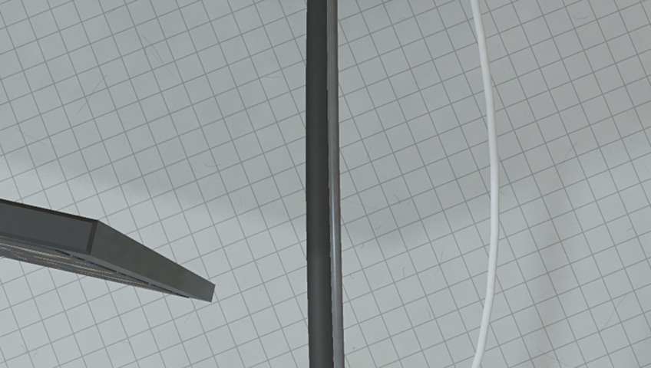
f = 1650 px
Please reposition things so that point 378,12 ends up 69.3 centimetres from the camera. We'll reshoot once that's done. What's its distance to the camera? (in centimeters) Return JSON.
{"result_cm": 86.8}
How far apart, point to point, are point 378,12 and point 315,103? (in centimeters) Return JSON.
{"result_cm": 20}
